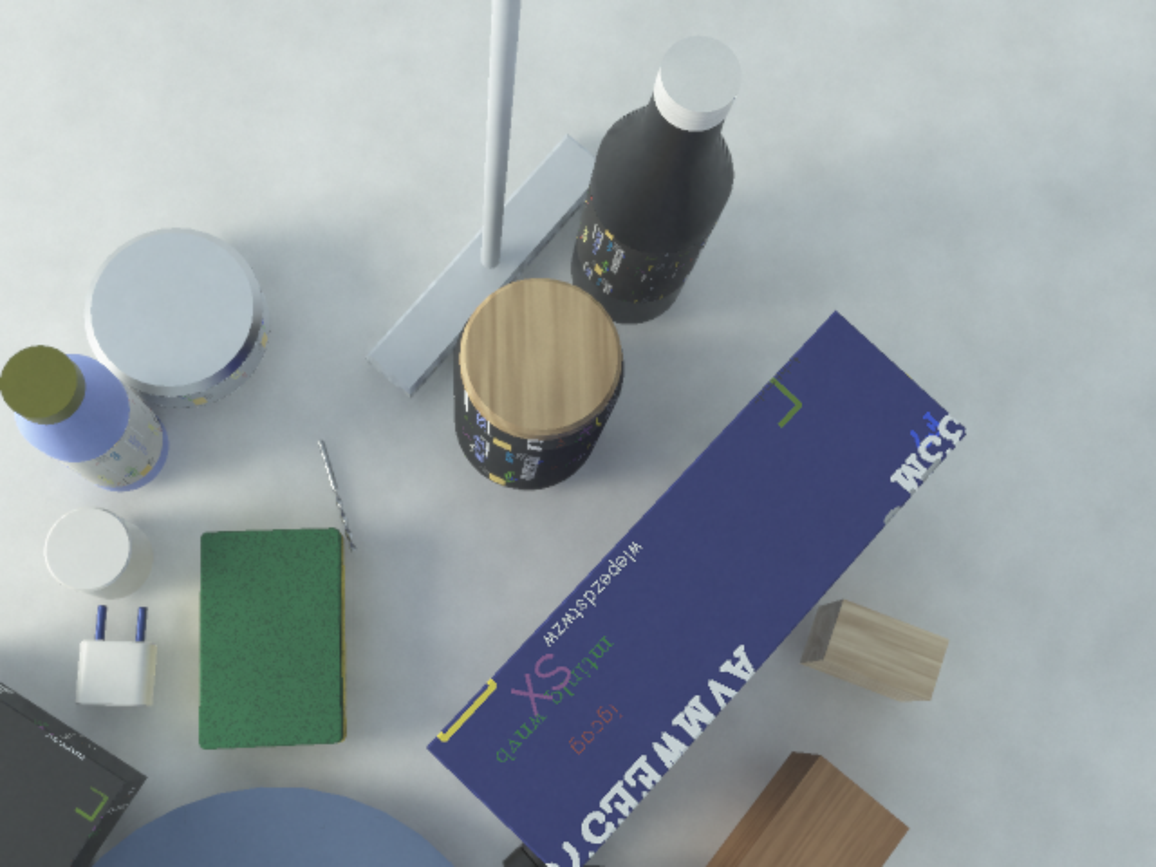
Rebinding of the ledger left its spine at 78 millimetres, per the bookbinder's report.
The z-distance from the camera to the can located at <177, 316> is 676 millimetres.
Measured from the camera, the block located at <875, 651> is 659 millimetres away.
